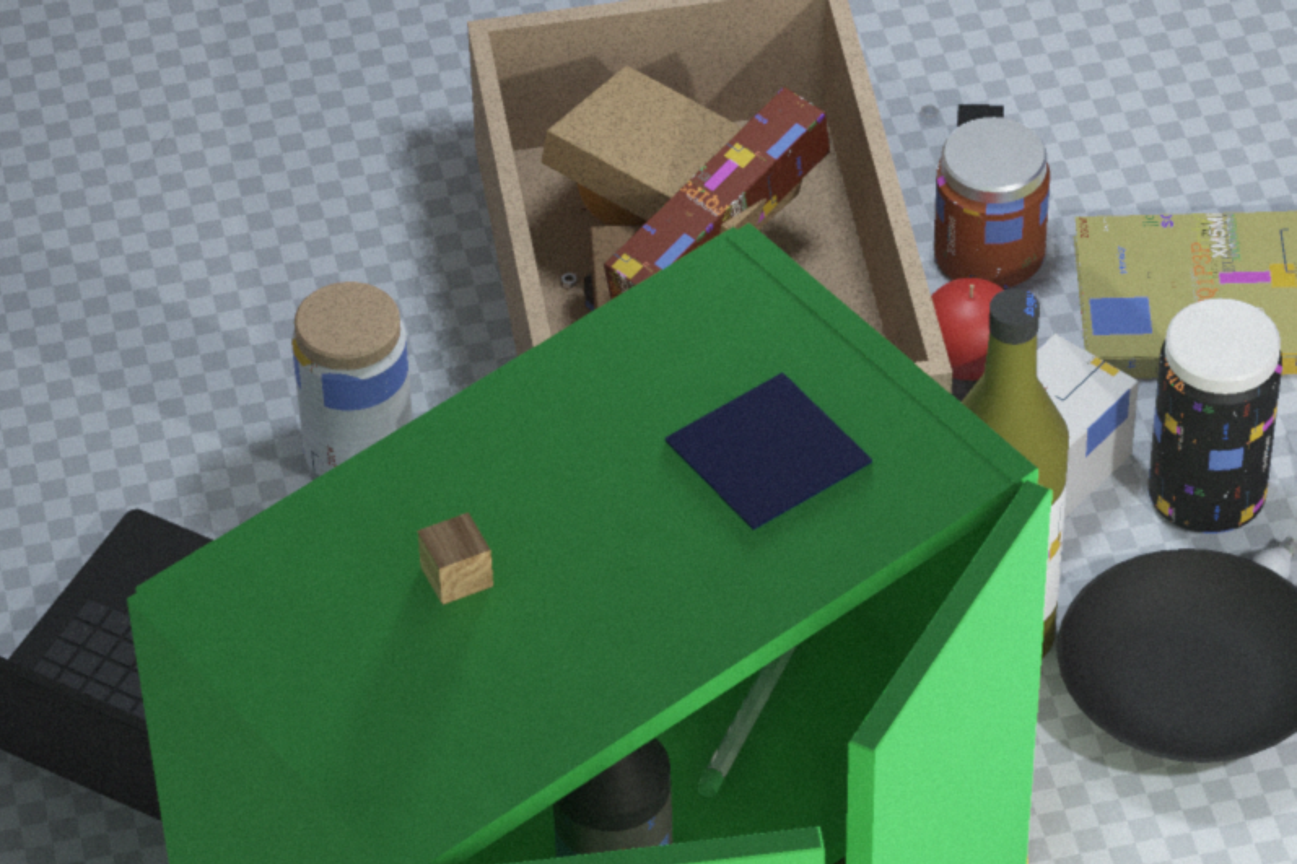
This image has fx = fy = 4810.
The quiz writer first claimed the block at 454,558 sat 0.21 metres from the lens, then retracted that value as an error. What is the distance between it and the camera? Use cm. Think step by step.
Real size ≈ 3.2 cm
Endpoints: (423, 569), (486, 546)
Size in the image = √((486 - 423)² + (569 - 546)²) = 67 px
Depth = focal length · real size / size in the image = 4810 · 3.2 / 67 = 229.7 cm
